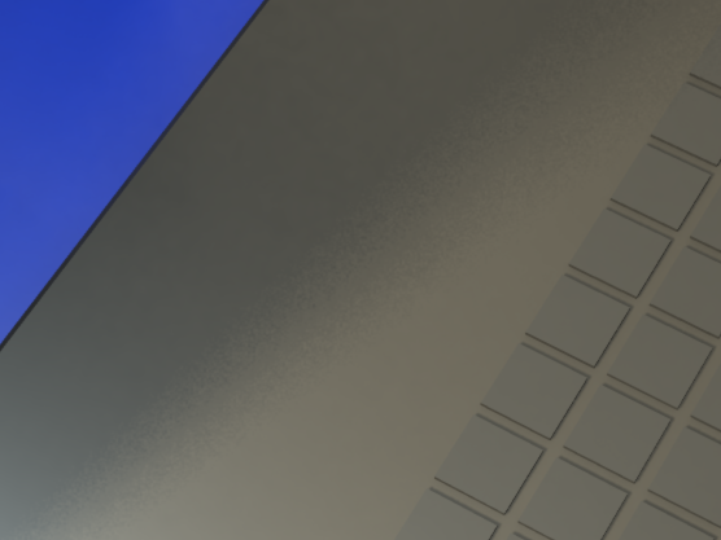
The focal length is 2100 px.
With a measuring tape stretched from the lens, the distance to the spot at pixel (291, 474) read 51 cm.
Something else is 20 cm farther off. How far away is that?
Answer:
71 cm
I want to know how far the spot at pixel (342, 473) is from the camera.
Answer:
51 cm
